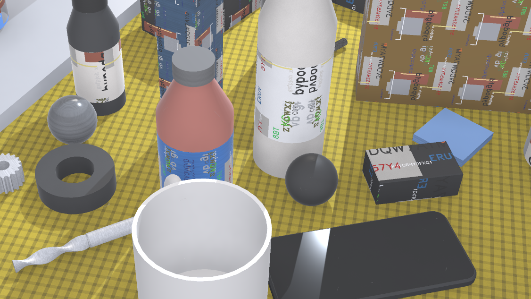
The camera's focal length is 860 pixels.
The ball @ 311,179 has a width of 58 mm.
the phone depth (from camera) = 909 mm
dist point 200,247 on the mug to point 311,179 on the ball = 151 mm
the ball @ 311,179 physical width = 58 mm
